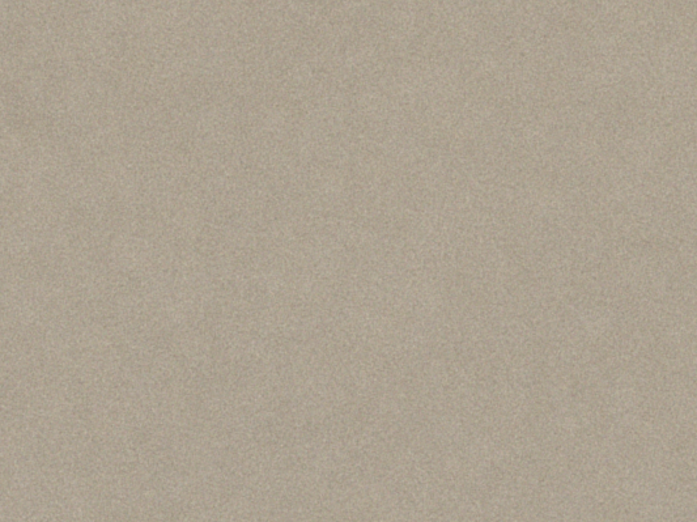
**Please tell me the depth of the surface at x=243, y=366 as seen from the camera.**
78.5cm

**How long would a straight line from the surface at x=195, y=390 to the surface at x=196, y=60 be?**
5.9cm

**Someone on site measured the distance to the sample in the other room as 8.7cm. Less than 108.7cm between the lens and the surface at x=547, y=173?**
yep

